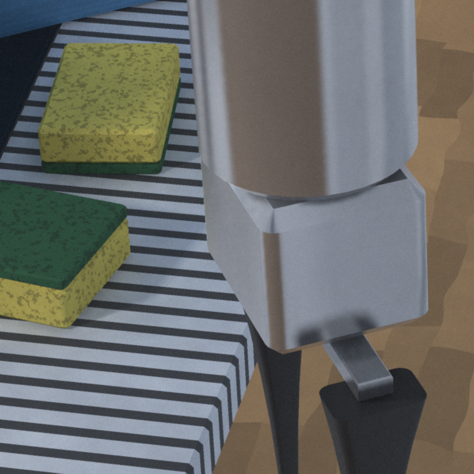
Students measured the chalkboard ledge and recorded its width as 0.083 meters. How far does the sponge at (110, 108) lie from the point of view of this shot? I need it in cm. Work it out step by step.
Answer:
Real size ≈ 6.8 cm
Edges: (45, 108), (175, 109)
Apparent size = sqrt((175 - 45)^2 + (109 - 108)^2) = 130 px
Focal length ≈ 2470 px
Distance from the camera = focal length * real size / apparent size = 2470 * 6.8 / 130 = 129.2 cm
